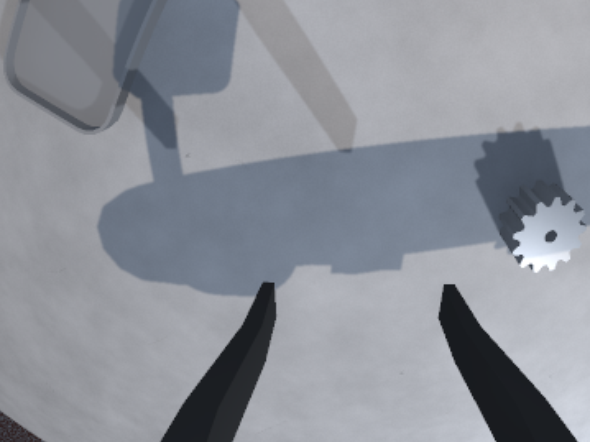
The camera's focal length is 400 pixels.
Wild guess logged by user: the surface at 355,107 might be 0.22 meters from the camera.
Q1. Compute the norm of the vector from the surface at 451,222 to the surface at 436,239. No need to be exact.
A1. 0.01 meters.

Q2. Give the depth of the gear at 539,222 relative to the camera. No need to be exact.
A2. 0.16 meters.

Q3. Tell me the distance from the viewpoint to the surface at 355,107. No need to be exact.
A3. 0.17 meters.

